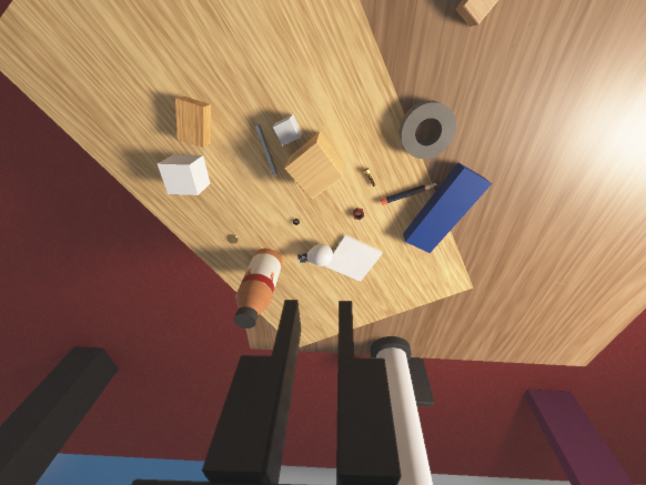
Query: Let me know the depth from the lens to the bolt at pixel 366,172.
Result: approx. 37.4 cm
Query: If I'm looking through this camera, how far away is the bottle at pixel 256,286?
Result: approx. 39.1 cm
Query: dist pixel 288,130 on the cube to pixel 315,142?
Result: approx. 4.5 cm
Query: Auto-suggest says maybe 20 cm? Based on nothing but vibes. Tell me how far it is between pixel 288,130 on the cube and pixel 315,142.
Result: approx. 4.5 cm
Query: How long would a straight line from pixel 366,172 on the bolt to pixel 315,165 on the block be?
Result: approx. 8.2 cm
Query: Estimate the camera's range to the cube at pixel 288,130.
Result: approx. 33.6 cm
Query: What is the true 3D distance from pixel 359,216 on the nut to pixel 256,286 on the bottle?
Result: approx. 18.5 cm
